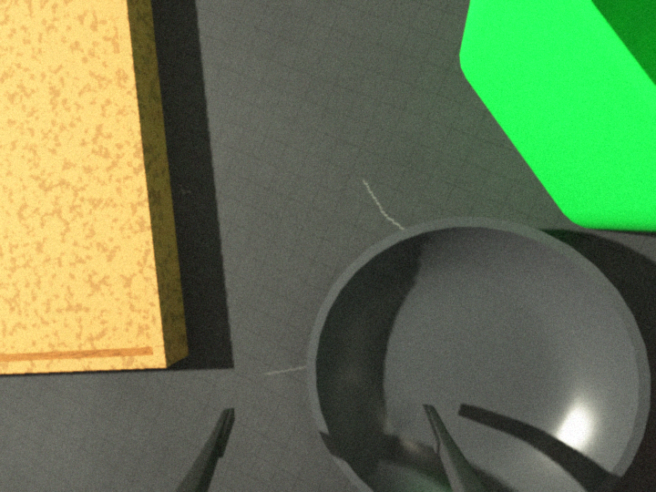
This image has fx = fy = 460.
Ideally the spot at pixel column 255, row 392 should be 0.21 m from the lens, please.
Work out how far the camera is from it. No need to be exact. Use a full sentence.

The spot at pixel column 255, row 392 sits 0.18 m from the camera.

